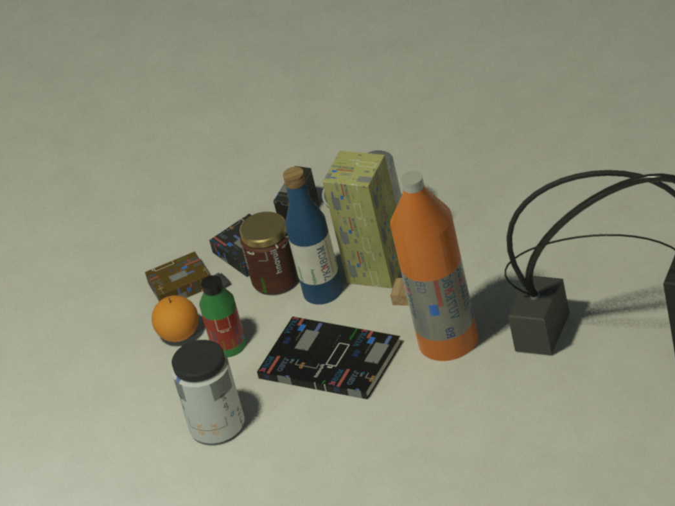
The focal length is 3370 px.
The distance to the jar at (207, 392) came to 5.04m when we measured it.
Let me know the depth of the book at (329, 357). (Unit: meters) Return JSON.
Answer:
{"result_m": 5.19}
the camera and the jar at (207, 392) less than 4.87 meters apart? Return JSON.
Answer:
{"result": false}
